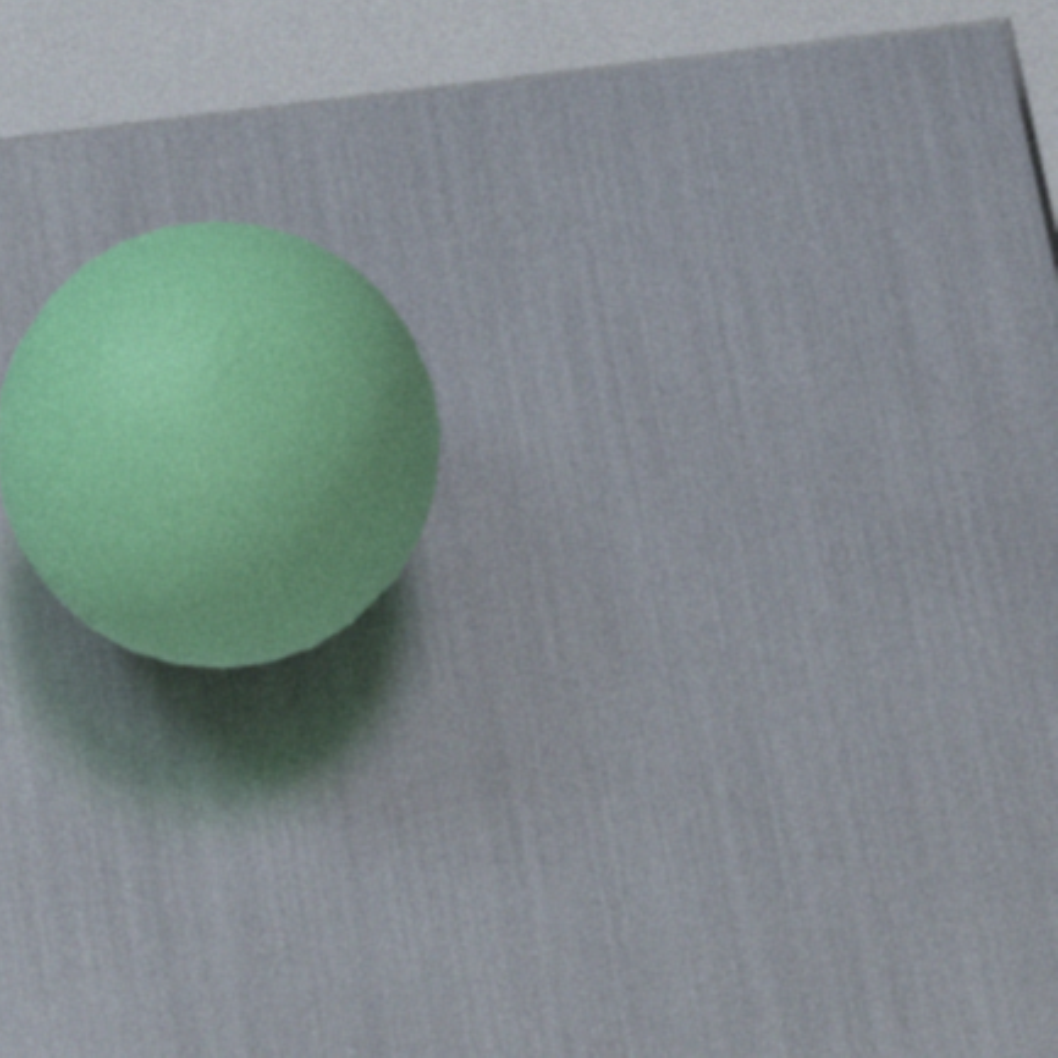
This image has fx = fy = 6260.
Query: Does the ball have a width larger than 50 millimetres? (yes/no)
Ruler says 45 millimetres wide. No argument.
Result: no
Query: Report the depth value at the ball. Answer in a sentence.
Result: It's 622 millimetres away.
